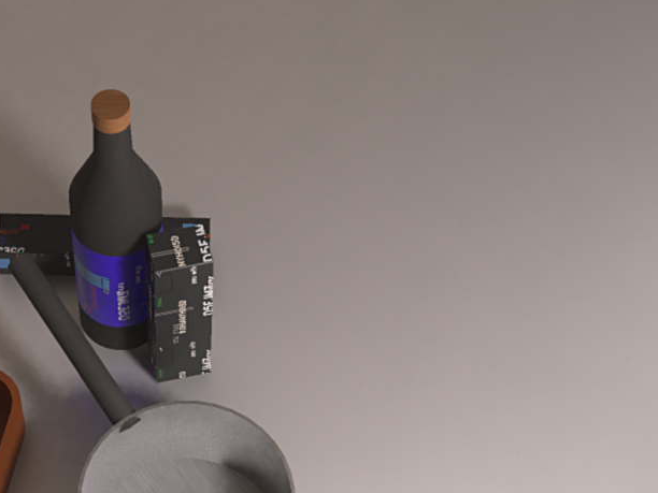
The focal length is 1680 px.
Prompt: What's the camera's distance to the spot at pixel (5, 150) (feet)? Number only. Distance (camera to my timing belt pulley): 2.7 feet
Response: 5.3

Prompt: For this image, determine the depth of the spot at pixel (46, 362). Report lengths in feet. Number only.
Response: 4.8

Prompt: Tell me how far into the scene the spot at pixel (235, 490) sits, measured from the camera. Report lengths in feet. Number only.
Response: 4.6

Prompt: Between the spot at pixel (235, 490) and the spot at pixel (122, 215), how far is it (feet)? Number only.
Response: 0.9

